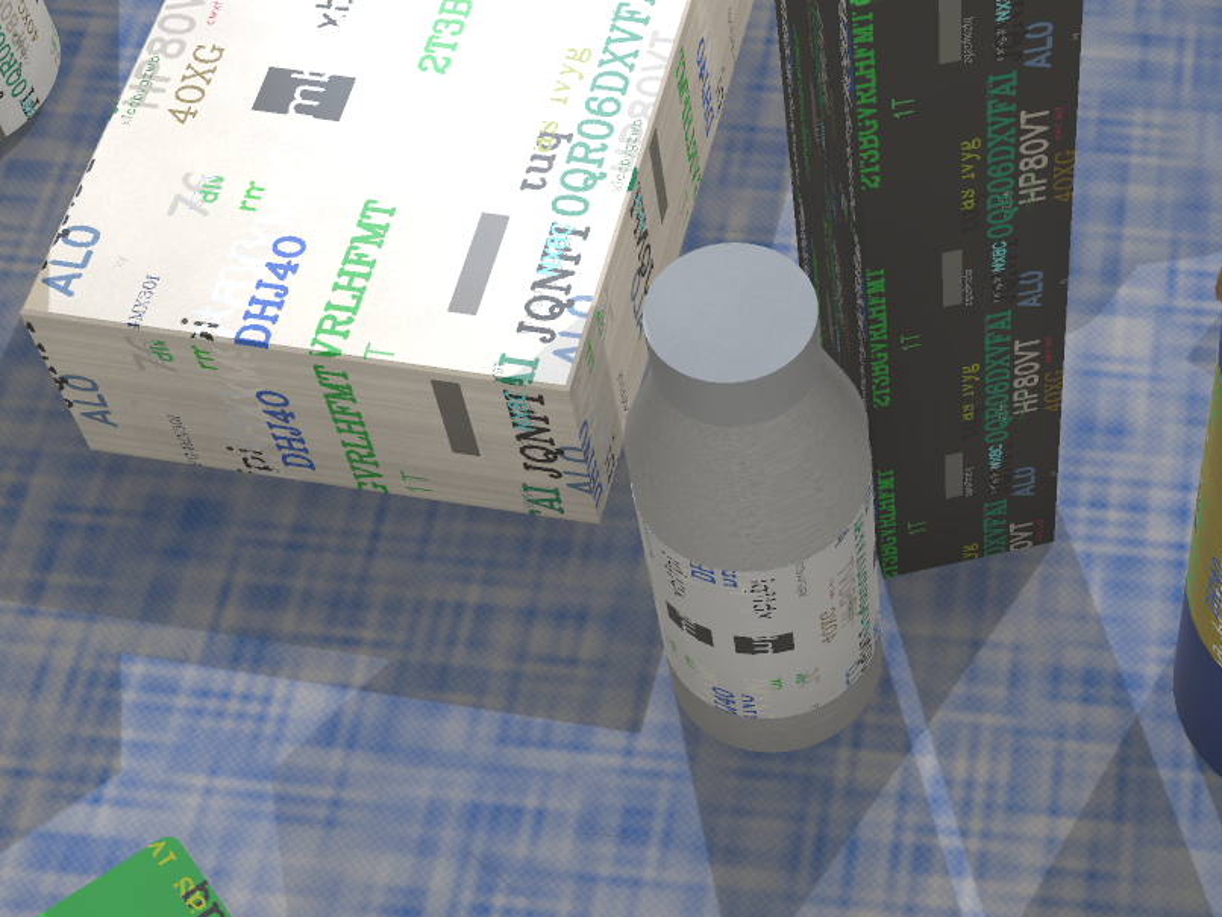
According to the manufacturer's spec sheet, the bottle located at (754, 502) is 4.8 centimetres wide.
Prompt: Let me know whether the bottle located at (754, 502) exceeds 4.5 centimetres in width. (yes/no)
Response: yes

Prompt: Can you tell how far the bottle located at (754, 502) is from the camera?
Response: That's 50.2 centimetres.

